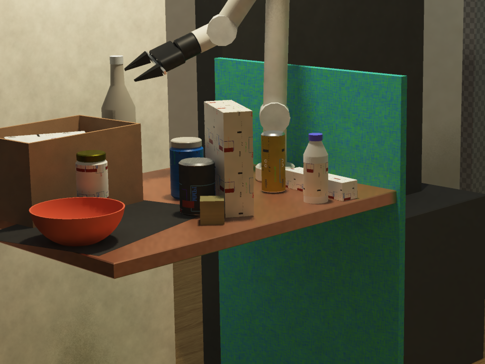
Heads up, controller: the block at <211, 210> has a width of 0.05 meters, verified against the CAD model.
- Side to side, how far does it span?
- 0.05 meters
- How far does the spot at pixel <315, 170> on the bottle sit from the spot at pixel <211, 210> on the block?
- 0.29 meters
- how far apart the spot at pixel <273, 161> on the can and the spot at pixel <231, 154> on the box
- 0.25 meters
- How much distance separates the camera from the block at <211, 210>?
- 2.53 meters
